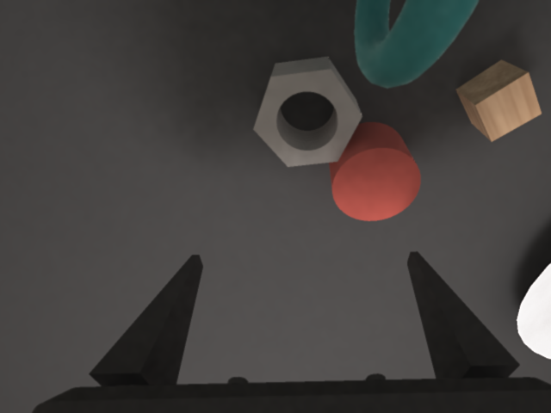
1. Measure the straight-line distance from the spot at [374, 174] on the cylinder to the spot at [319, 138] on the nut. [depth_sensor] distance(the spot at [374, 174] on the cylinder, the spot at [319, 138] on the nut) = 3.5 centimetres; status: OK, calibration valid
3.5 centimetres
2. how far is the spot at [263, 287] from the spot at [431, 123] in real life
18.4 centimetres
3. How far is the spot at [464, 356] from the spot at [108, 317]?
31.3 centimetres
